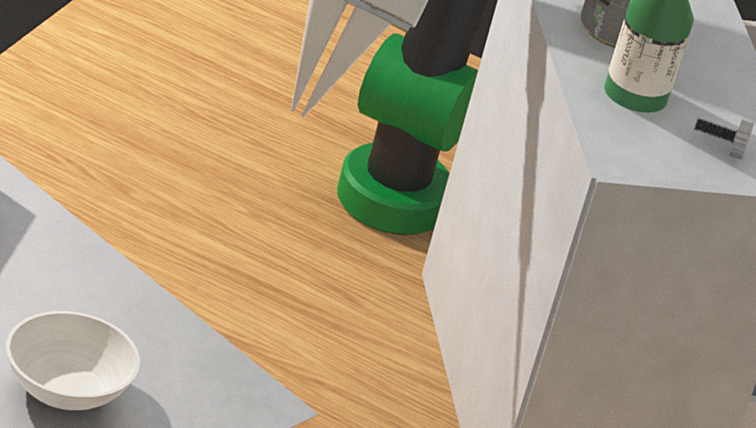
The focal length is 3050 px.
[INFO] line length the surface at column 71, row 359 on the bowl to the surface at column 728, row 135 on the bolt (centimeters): 58
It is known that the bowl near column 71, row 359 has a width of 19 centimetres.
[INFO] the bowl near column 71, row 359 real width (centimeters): 19
